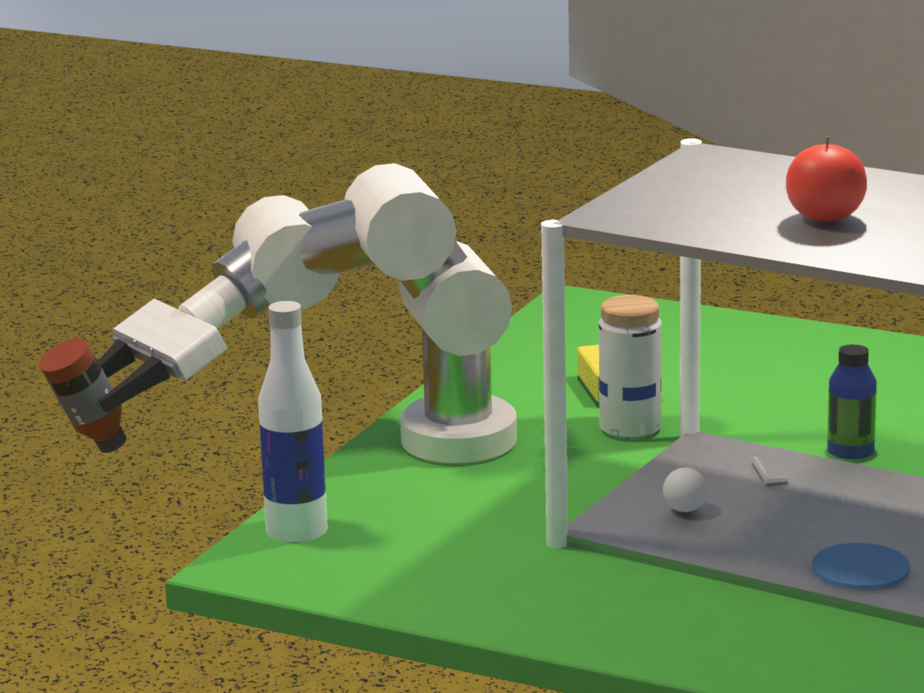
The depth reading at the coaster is 245 centimeters.
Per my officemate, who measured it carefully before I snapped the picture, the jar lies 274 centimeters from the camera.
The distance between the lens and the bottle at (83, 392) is 261 centimeters.
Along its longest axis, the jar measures 15 centimeters.
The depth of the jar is 274 centimeters.
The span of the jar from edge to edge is 6 centimeters.
